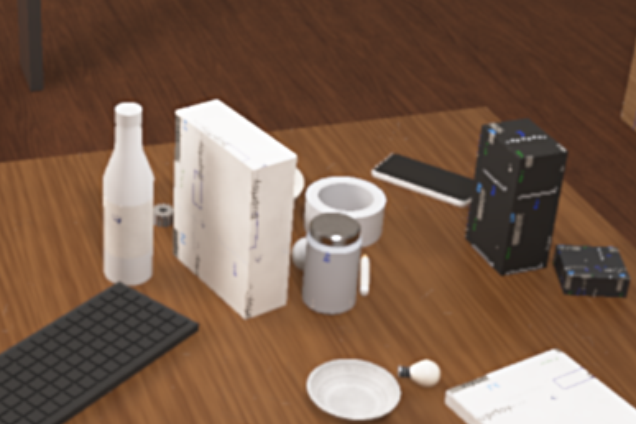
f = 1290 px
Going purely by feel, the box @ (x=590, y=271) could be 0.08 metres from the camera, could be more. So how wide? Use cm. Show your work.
Depth ~ 162.0 cm
Opposite edges: (554, 269), (626, 272)
Span in the image = sqrt((626 - 554)**2 + (272 - 269)**2) = 72 px
Physical span = depth * span in the image / focal length = 162.0 * 72 / 1290 = 9.0 cm
